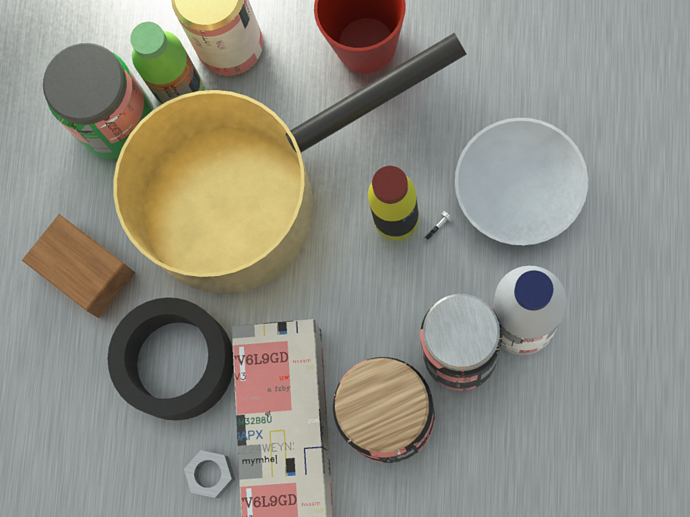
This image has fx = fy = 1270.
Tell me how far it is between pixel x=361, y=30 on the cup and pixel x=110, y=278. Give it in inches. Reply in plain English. Straight-line distance, pixel x=361, y=30 on the cup to pixel x=110, y=278: 13.3 inches.
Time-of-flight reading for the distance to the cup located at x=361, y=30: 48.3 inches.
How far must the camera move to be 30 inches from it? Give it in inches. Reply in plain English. It works out to 18.3 inches.
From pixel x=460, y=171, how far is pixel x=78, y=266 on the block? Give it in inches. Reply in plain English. Going straight from pixel x=78, y=266 on the block to pixel x=460, y=171 covers 14.2 inches.
